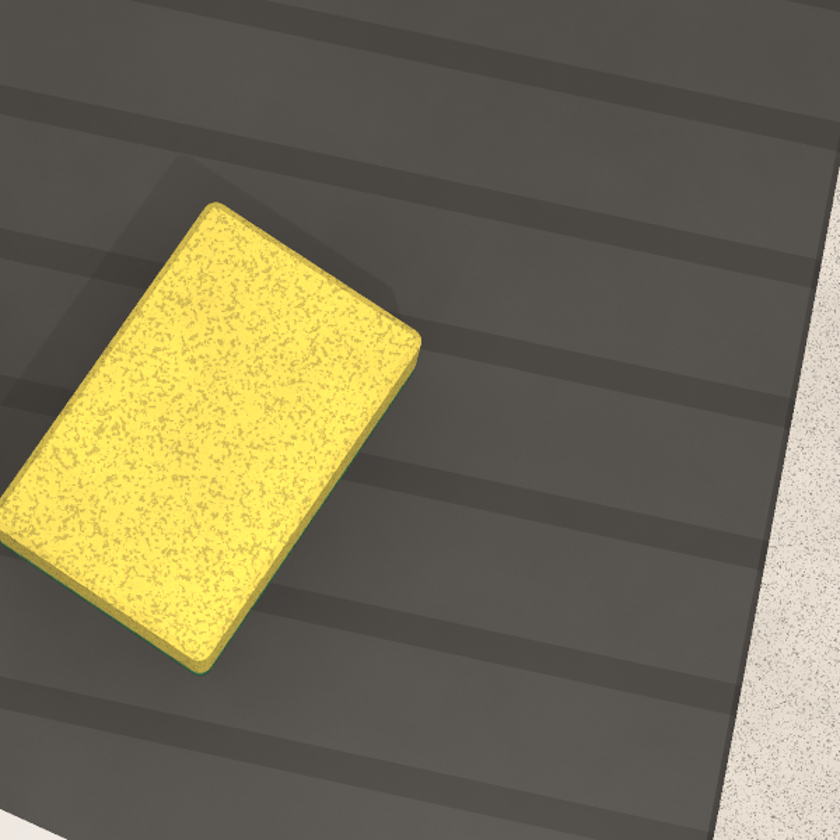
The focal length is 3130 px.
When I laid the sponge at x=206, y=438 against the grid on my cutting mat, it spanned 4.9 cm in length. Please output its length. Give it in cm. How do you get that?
Real span ≈ 4.9 cm (as stated)
So the length is 4.9 cm.
